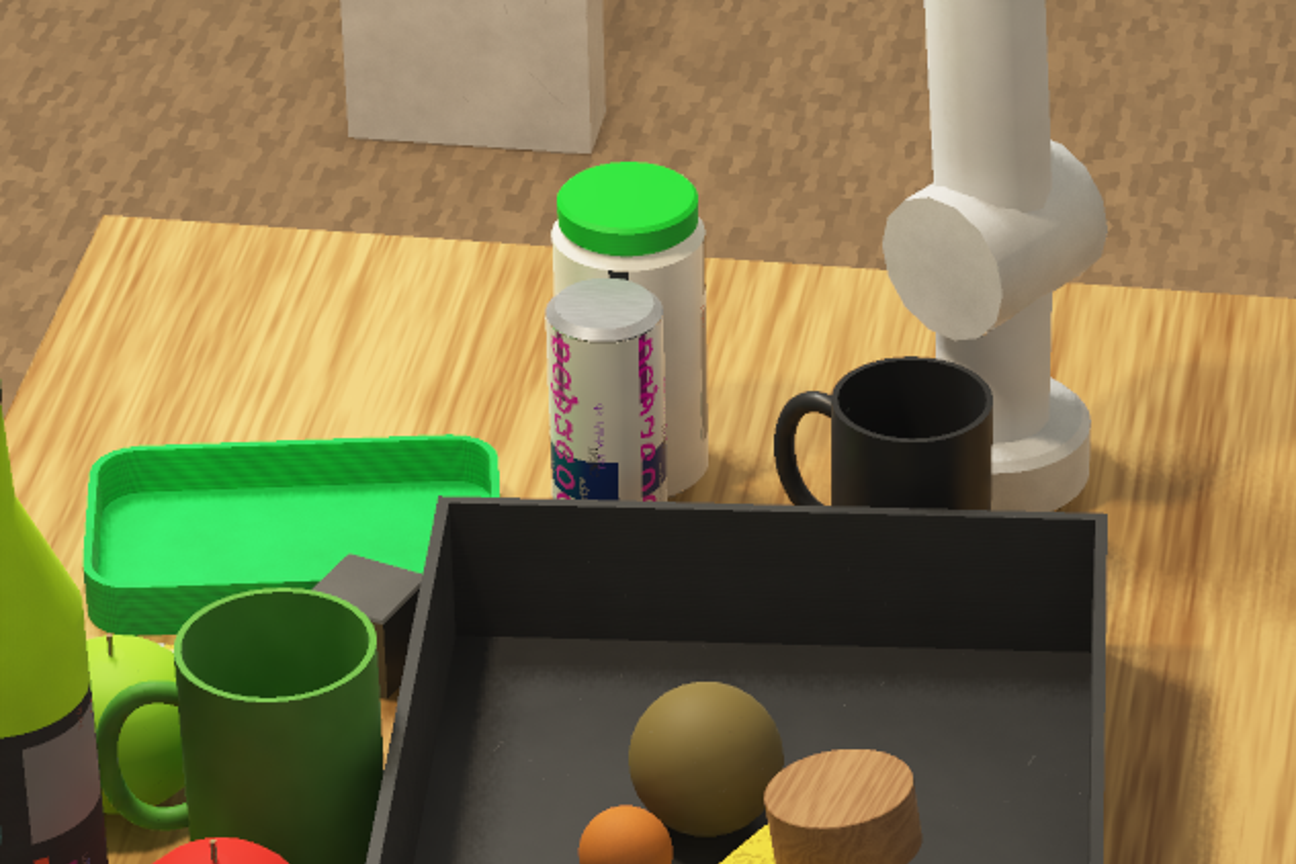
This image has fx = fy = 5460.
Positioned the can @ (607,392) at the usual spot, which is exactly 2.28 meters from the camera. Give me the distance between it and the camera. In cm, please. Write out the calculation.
Distance ≈ 228.0 cm, as given
There's nothing to calculate: the depth is 228.0 cm.
